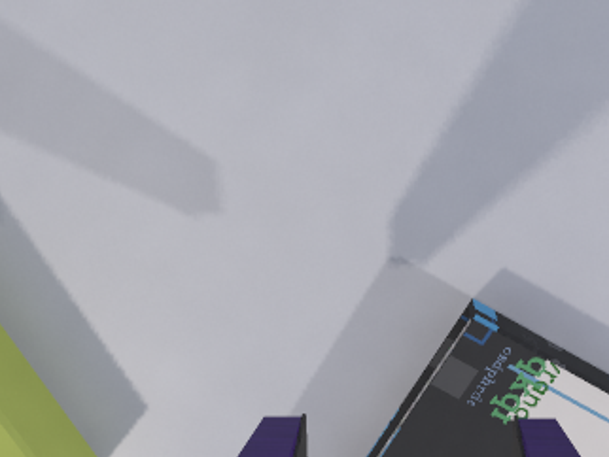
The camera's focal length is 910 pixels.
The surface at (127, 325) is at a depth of 221 mm.
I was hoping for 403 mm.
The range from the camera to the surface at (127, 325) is 221 mm.
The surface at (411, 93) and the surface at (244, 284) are 59 mm apart.
